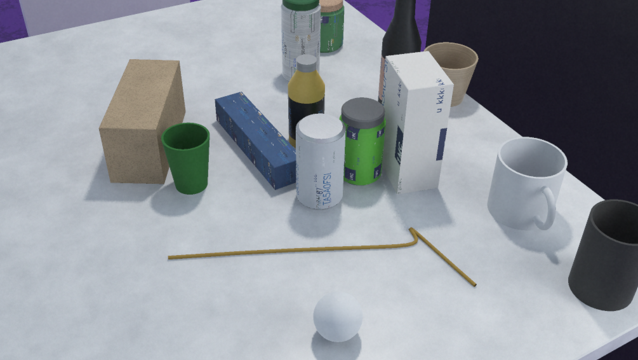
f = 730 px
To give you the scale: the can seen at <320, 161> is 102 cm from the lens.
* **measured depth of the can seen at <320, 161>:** 102 cm
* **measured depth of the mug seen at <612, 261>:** 88 cm
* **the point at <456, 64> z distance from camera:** 132 cm
